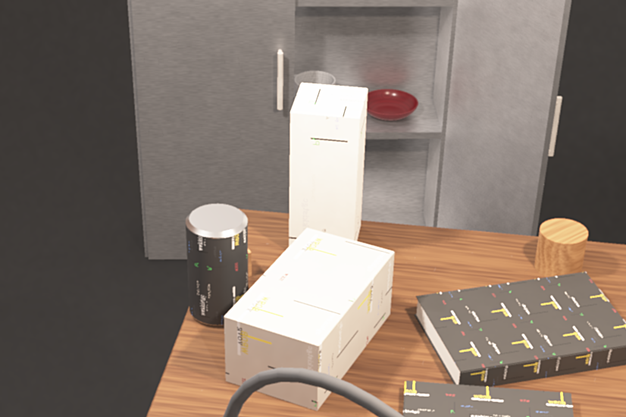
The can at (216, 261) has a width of 0.06 m.
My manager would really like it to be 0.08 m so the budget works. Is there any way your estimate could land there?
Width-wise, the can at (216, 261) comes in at 0.06 m.
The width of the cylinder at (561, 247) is 0.05 m.
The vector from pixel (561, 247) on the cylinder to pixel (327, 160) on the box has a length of 0.29 m.
